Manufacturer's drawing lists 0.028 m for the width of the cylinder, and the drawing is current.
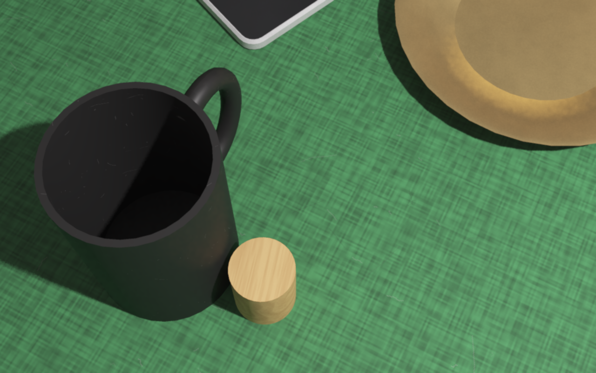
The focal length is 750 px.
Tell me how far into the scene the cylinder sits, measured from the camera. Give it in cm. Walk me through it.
True size ≈ 2.8 cm (as stated)
Endpoints: (230, 281), (295, 280)
Size in pixels = √((295 - 230)² + (281 - 280)²) = 65 px
Distance from the camera = focal length × true size / size in pixels = 750 × 2.8 / 65 = 32.3 cm
